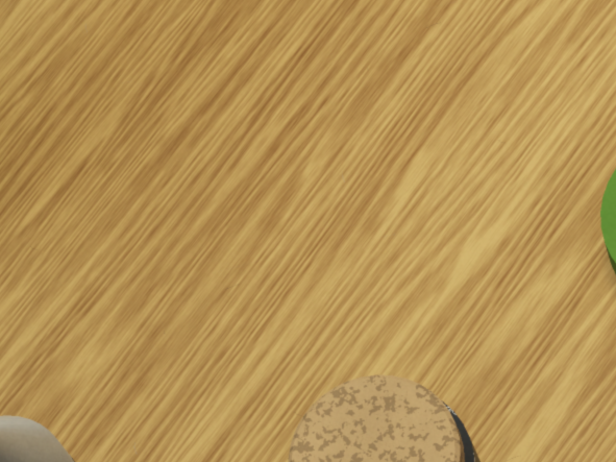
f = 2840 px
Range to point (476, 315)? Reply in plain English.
Depth: 1.37 m.
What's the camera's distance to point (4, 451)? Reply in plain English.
Roughly 1.2 m.
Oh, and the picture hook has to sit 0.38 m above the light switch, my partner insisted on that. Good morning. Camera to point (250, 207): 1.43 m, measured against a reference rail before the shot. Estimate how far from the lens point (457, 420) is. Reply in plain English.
Depth: 1.25 m.
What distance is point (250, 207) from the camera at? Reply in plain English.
The camera is 1.43 m from point (250, 207).
